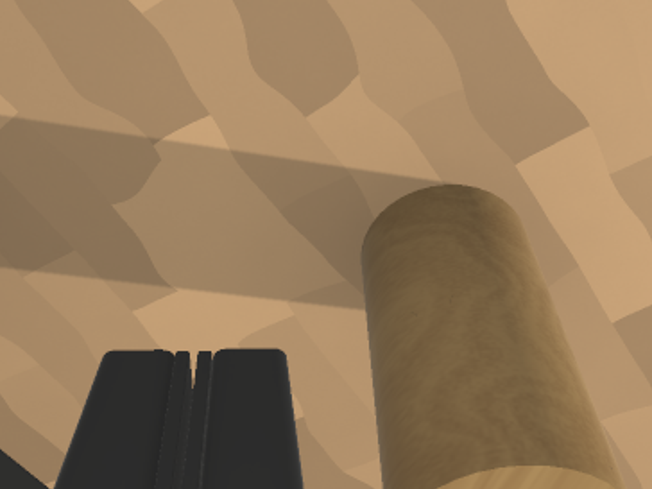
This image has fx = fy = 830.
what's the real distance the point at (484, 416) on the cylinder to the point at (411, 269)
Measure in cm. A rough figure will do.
4 centimetres
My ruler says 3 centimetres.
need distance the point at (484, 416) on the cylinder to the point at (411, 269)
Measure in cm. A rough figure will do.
3 centimetres
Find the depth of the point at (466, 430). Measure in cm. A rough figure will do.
9 centimetres
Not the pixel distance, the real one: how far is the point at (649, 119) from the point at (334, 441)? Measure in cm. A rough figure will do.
9 centimetres
